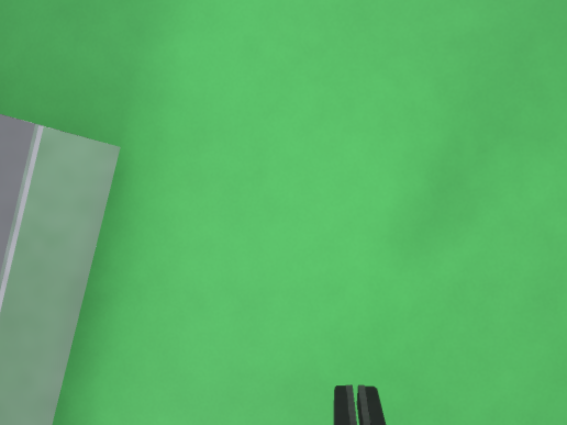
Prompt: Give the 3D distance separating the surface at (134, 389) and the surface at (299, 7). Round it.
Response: 10 cm

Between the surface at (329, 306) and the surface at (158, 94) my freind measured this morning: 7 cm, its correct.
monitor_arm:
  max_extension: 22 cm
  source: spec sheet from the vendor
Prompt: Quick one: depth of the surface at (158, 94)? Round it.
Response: 13 cm

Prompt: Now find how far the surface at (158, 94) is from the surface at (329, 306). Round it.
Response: 7 cm

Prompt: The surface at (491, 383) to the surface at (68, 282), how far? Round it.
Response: 11 cm

